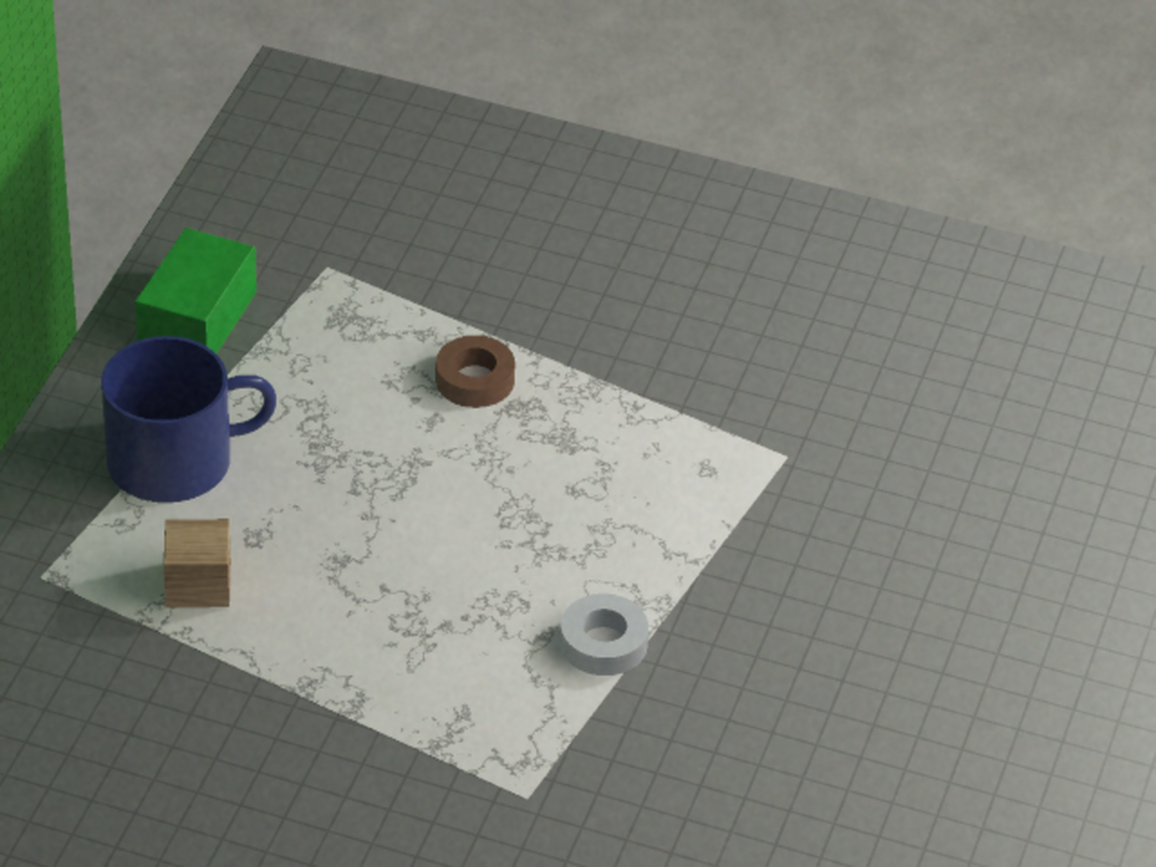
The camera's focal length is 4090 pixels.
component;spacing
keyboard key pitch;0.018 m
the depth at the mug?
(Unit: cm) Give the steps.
True span ≈ 10.7 cm
Endpoints: (101, 383), (229, 454)
Span in pixels = √((229 − 101)² + (454 − 383)²) = 146 px
Distance from the camera = focal length × true span / span in pixels = 4090 × 10.7 / 146 = 299.7 cm
